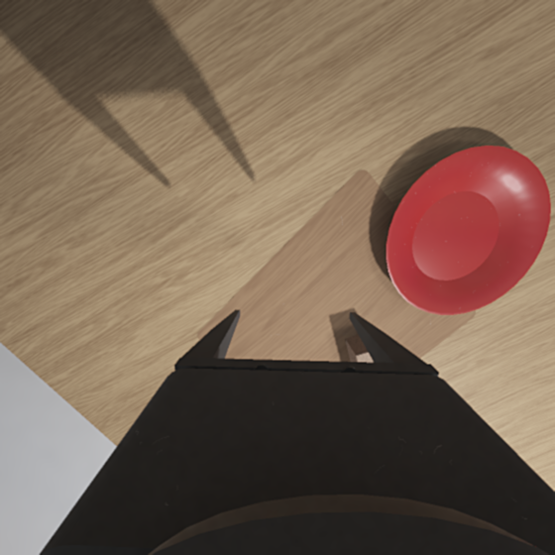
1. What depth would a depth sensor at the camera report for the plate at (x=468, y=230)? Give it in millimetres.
228
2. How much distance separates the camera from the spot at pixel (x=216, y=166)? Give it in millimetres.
203
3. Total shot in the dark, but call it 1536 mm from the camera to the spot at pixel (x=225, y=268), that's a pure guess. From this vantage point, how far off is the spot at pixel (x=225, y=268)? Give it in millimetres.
231
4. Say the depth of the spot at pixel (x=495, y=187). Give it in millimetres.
213
